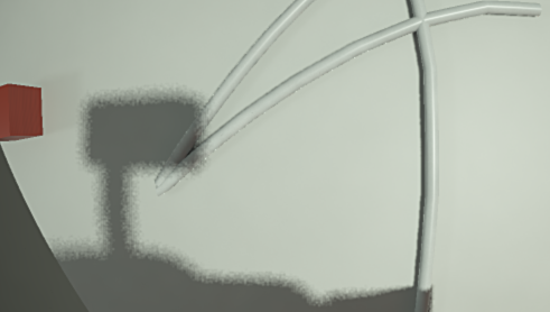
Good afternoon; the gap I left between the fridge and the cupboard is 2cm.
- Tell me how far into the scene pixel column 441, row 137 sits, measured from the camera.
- approximately 17.5cm
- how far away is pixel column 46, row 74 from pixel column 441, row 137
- approximately 22.8cm
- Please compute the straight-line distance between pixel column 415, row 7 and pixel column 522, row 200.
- approximately 10.9cm
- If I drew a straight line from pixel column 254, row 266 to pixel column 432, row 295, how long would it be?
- approximately 9.2cm
